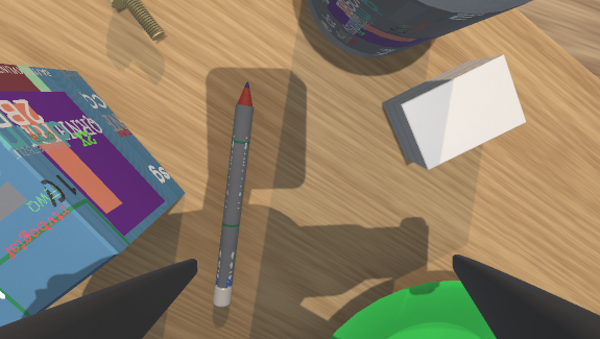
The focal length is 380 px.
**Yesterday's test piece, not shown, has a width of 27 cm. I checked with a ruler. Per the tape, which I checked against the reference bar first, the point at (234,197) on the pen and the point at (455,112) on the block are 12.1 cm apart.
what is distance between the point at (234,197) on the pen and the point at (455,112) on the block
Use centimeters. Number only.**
12.1

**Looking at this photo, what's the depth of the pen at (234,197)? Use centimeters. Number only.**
20.7

